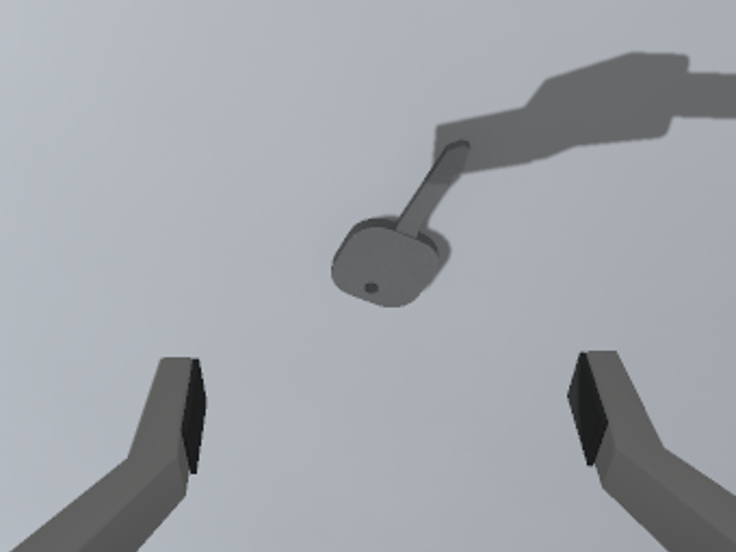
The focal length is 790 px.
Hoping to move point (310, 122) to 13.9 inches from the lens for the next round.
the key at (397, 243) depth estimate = 7.8 inches
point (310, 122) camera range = 7 inches
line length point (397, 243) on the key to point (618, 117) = 2.3 inches
